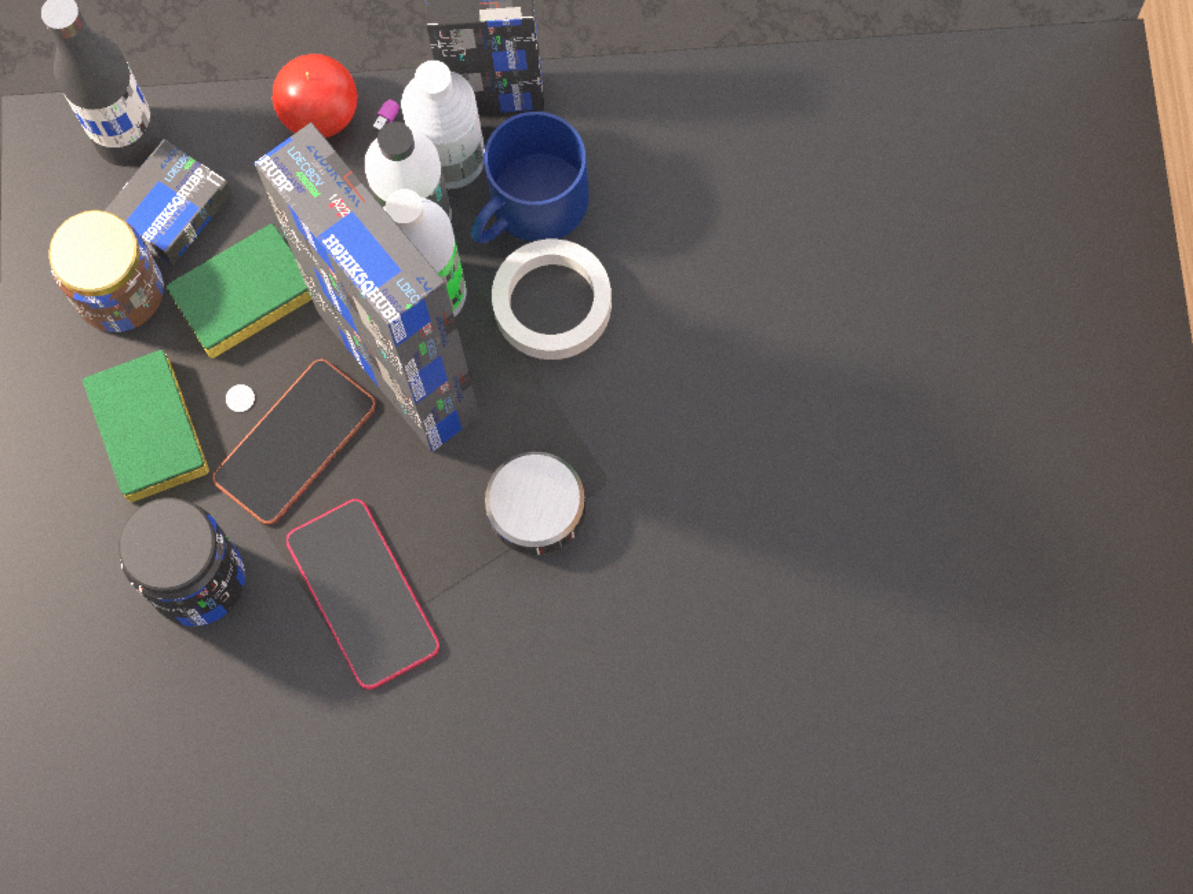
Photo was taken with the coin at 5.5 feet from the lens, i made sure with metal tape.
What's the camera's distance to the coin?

The answer is 5.5 feet.

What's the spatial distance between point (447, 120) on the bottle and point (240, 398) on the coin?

Straight line: 0.9 feet.

